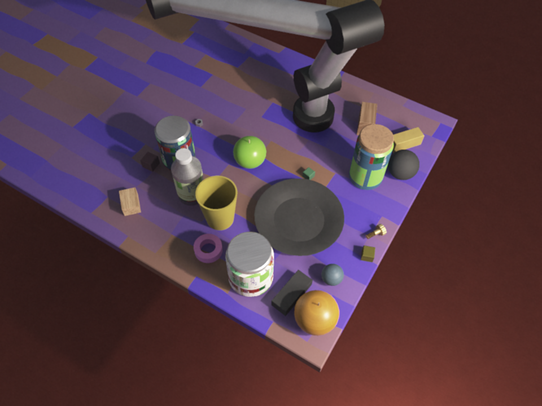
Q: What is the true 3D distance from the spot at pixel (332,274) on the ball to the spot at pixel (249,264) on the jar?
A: 171 mm
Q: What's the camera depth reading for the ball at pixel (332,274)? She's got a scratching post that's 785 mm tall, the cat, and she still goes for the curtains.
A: Somewhere near 989 mm.
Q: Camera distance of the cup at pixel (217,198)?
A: Approximately 1086 mm.
